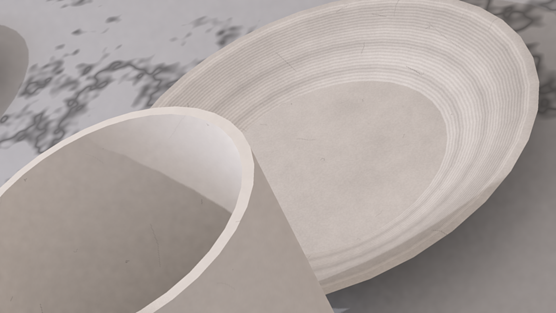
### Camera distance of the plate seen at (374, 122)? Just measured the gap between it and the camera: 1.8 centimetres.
Roughly 40.3 centimetres. The 1.8 centimetres figure must have the wrong number or unit.

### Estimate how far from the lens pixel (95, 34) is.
about 55.8 centimetres

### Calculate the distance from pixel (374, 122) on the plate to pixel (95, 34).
about 21.5 centimetres

